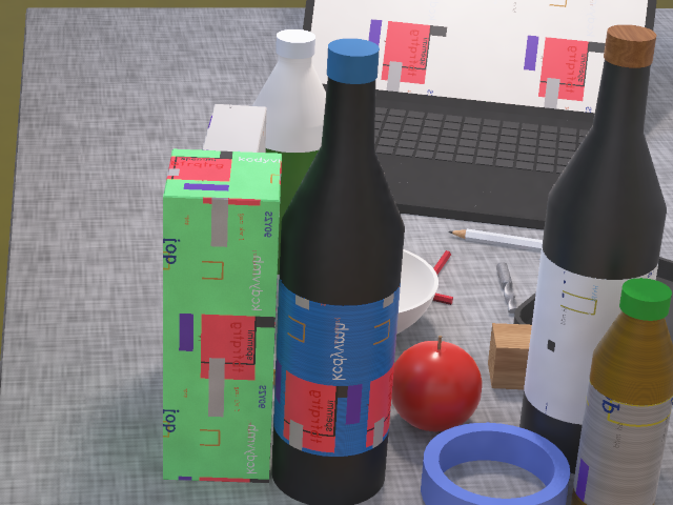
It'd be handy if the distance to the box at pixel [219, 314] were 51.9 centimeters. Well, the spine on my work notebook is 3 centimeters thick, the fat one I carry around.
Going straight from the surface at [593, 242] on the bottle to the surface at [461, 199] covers 43.1 centimeters.
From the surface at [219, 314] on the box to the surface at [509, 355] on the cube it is 26.1 centimeters.
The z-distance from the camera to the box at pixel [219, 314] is 98.3 centimeters.
